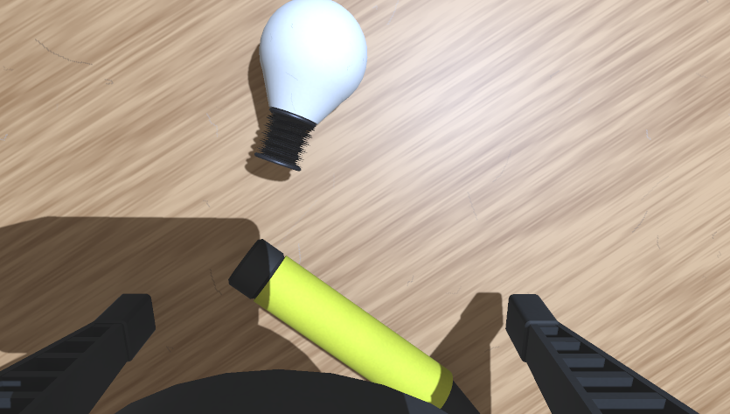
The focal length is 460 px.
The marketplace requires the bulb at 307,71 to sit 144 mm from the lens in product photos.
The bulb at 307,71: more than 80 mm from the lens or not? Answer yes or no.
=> yes
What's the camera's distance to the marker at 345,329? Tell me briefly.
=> The marker at 345,329 sits 132 mm from the camera.
